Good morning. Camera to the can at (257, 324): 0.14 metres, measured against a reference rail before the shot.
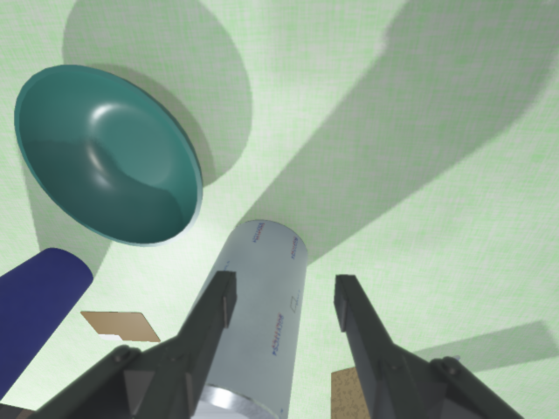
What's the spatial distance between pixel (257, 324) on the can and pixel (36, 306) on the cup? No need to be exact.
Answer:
0.22 metres.
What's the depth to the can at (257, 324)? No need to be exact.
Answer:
0.14 metres.
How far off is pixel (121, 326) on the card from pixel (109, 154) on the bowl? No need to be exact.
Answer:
0.24 metres.
